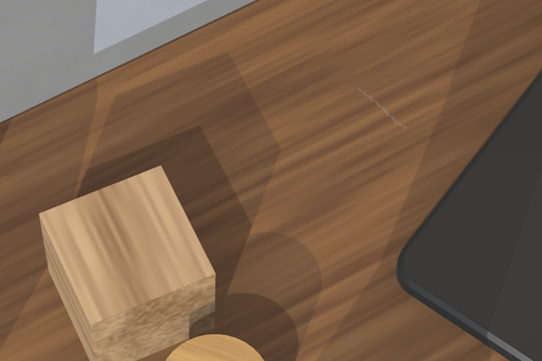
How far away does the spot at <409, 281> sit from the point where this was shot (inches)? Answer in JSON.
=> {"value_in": 22.7}
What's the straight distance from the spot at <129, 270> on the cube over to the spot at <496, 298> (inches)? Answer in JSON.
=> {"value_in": 4.7}
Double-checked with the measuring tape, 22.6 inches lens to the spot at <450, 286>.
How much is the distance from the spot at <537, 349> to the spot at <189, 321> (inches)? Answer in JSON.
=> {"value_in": 4.3}
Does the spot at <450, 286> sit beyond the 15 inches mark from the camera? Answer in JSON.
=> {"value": true}
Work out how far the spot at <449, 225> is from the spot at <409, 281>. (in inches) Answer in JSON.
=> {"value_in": 0.9}
